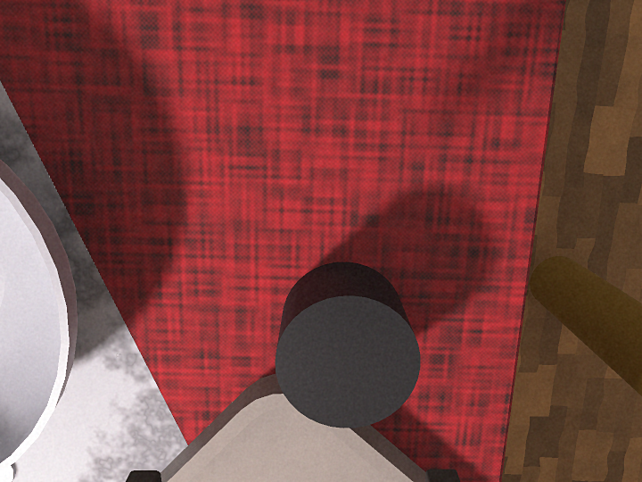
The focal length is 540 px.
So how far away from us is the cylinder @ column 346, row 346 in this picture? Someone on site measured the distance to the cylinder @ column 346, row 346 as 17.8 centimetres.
17.8 centimetres.
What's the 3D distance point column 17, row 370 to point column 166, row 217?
8.4 centimetres.
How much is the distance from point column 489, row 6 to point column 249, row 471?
20.6 centimetres.
